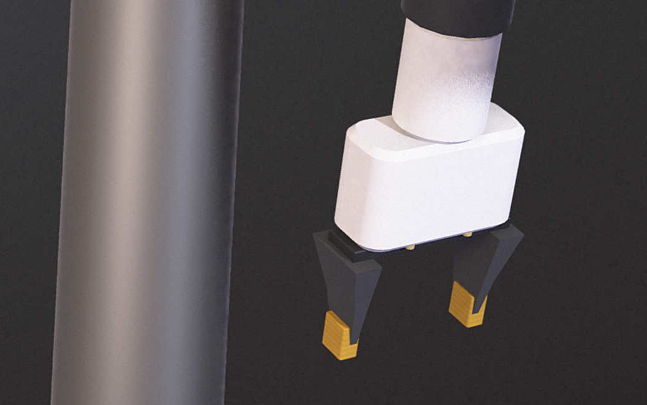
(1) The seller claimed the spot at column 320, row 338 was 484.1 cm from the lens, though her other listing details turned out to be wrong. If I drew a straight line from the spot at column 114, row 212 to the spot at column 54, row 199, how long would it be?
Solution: 357.7 cm
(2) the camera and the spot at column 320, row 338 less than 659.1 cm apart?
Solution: yes
